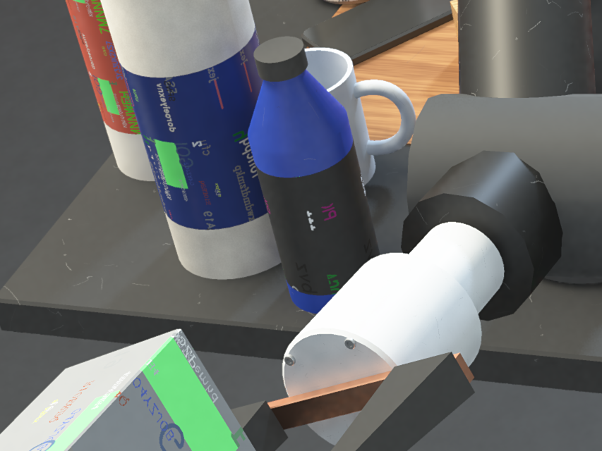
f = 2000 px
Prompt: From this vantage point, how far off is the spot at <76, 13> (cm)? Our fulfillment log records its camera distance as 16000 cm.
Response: About 136.1 cm, going by the photo. Is 16000 cm a typo?

